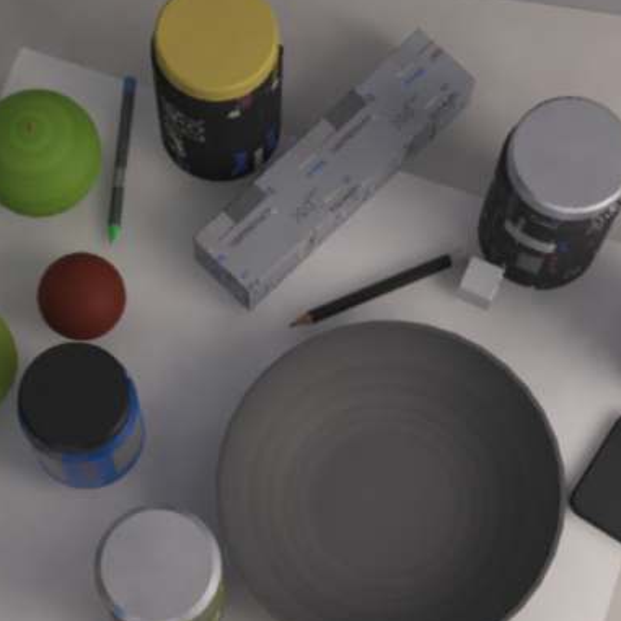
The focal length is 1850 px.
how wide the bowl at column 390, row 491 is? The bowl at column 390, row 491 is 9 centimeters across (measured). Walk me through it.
Actual span = 9.0 cm (as stated)
Answer: 9.0 cm
